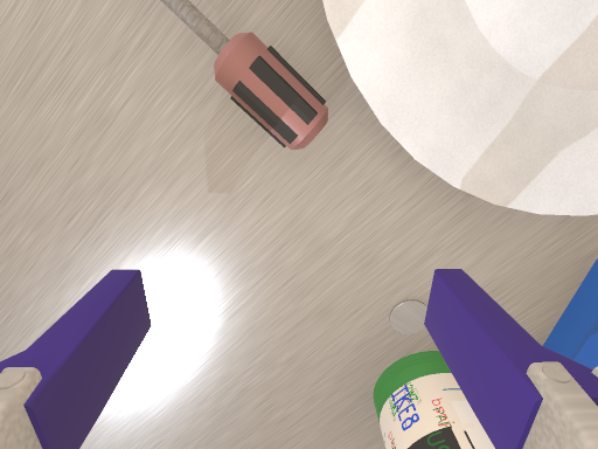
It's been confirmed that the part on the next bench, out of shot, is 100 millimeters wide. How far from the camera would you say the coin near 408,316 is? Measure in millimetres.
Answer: approx. 163 millimeters
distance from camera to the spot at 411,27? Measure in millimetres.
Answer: approx. 110 millimeters
